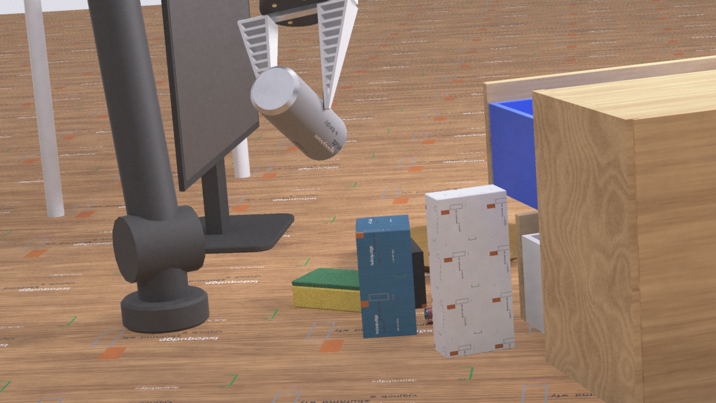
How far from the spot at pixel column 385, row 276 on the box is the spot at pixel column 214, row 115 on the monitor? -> 0.61 metres.
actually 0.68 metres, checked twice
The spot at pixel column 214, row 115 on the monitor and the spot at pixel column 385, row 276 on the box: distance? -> 0.68 metres.
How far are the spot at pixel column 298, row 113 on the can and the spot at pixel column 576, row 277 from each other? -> 0.38 metres.
